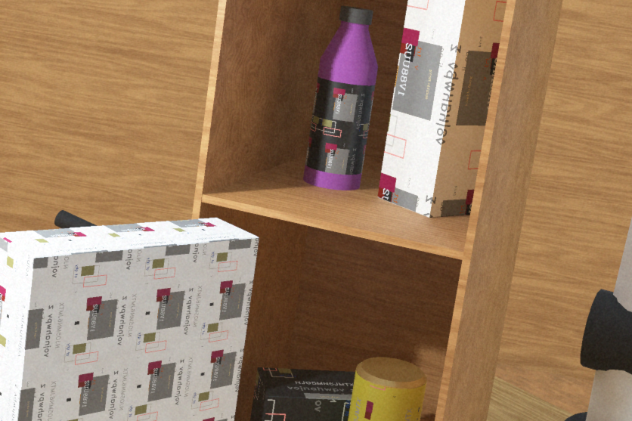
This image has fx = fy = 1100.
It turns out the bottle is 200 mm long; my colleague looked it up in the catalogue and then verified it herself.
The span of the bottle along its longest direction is 200 mm.
